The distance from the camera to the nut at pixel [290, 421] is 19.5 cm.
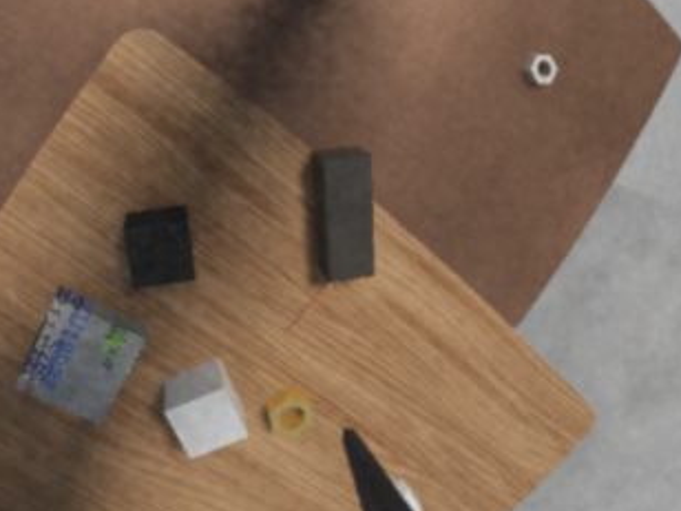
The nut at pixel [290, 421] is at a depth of 19.5 cm.
